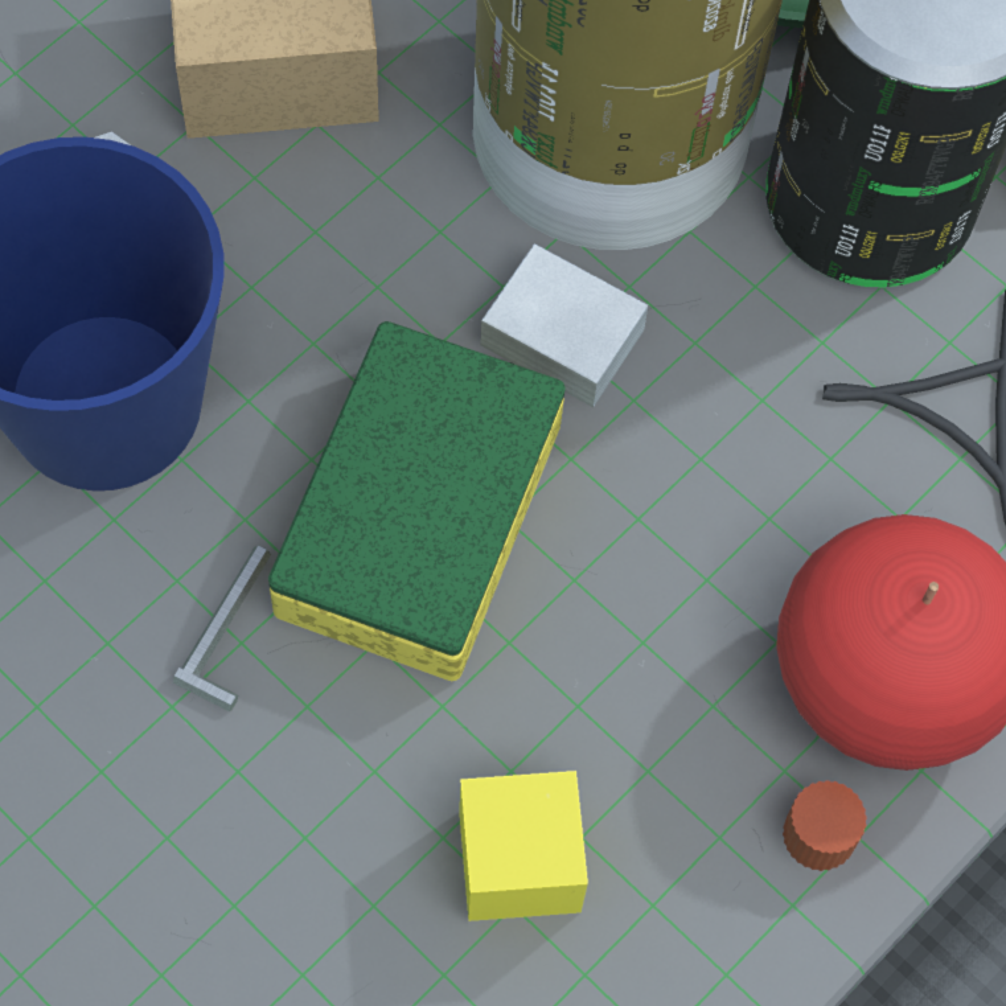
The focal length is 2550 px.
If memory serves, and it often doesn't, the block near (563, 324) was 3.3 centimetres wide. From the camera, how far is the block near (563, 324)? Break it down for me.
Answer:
Real size ≈ 4.2 cm
Opposite edges: (502, 291), (624, 358)
Size in pixels = √((624 − 502)² + (358 − 291)²) = 139 px
Distance = focal length × real size / size in pixels = 2550 × 4.2 / 139 = 77.1 cm
